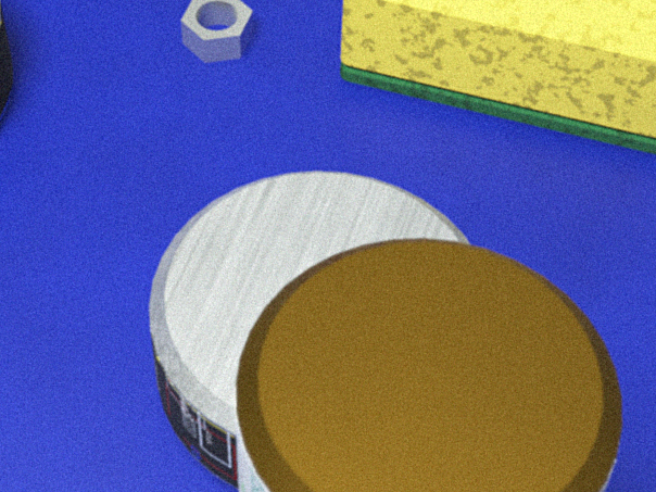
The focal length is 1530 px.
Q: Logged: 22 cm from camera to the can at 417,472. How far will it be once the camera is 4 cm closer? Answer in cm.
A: That would be 18 cm.
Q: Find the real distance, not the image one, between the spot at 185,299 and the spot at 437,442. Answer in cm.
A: Straight line: 11.8 cm.
